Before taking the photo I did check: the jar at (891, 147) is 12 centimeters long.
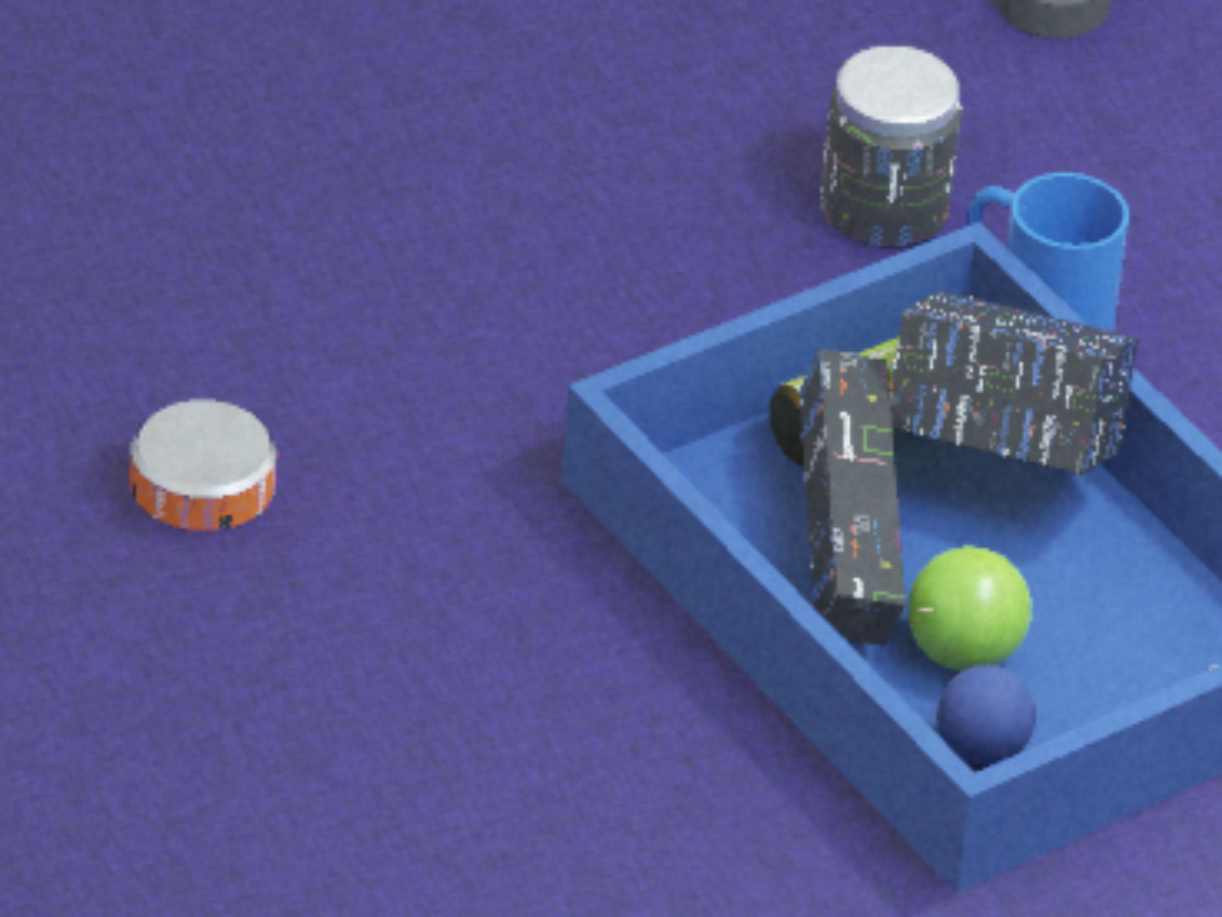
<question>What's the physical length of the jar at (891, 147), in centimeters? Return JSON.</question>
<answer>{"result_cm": 12}</answer>
